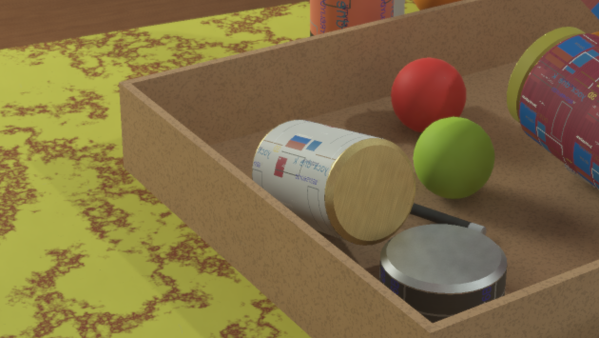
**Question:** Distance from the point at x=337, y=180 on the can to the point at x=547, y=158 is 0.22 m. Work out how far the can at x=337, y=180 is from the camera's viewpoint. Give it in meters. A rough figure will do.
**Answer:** Approx. 0.76 m.

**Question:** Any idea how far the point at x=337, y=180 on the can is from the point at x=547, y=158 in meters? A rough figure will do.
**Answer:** 0.22 m.

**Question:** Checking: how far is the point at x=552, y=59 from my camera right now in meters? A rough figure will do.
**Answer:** Approx. 0.8 m.

